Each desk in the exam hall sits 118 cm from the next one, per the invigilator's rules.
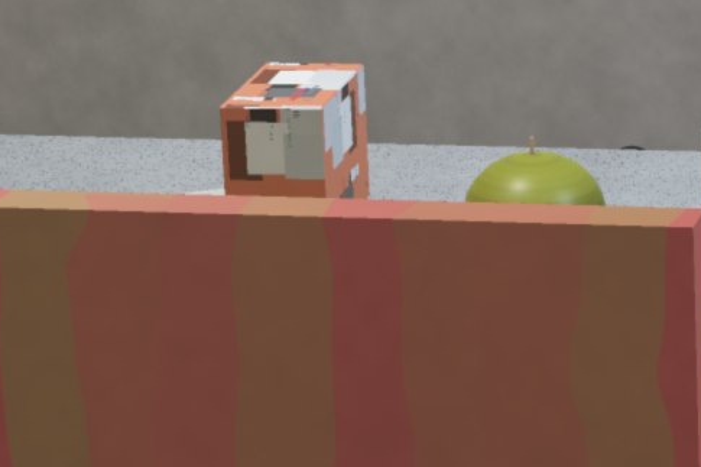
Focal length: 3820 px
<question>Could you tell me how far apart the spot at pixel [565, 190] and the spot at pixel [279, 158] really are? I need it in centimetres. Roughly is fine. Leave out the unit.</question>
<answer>22</answer>
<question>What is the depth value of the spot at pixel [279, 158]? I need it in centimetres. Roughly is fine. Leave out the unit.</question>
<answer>194</answer>
